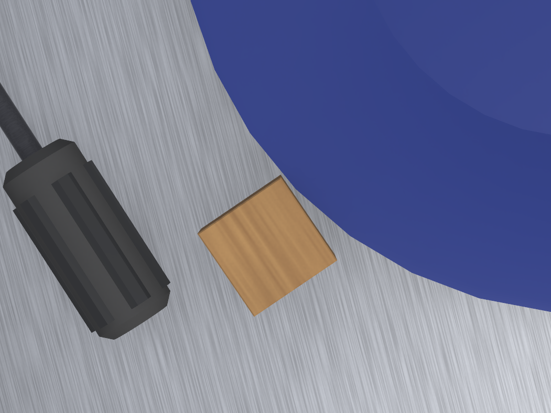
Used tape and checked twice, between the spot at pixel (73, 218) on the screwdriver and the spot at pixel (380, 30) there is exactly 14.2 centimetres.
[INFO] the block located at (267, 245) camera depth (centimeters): 75.3
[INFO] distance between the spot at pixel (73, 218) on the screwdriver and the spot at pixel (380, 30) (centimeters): 14.2
